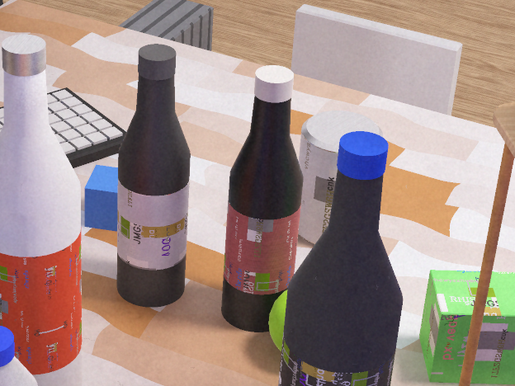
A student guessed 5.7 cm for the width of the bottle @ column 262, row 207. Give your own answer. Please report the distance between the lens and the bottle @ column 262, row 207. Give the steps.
True size ≈ 5.8 cm
Opposite edges: (229, 196), (300, 201)
Size in the image = √((300 - 229)² + (201 - 196)²) = 71 px
Focal length ≈ 1370 px
Depth = focal length × true size / size in the image = 1370 × 5.8 / 71 = 111.9 cm
